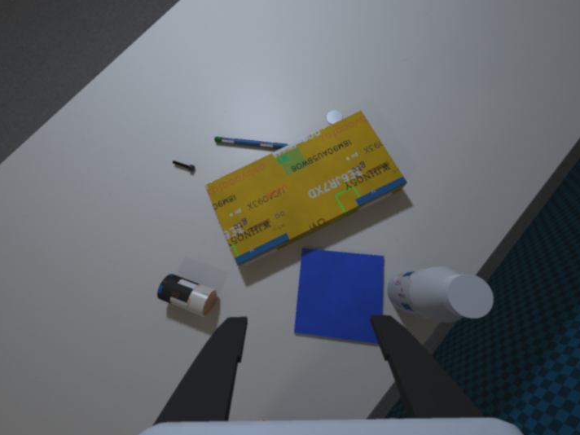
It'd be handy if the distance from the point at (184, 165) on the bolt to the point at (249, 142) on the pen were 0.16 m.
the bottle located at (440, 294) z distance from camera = 0.206 m
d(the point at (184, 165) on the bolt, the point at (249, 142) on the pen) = 0.098 m
